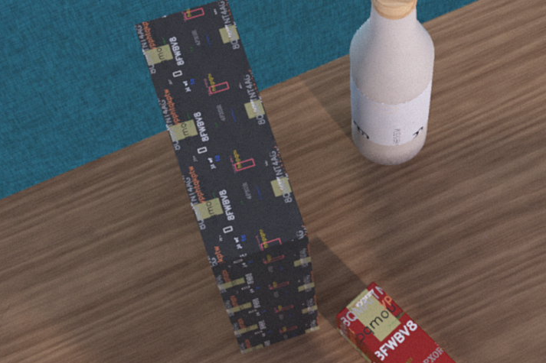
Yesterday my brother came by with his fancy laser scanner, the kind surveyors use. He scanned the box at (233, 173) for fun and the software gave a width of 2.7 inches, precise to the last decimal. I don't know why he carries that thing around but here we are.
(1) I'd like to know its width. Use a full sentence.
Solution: Edge to edge, the box at (233, 173) spans 2.7 inches.
